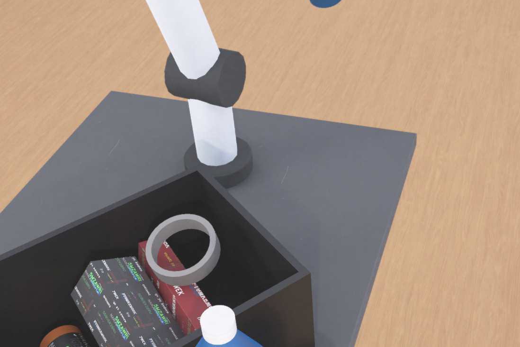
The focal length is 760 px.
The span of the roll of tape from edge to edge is 9 cm.
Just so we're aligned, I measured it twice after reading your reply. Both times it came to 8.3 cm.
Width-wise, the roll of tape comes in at 8.3 cm.
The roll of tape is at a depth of 90.6 cm.
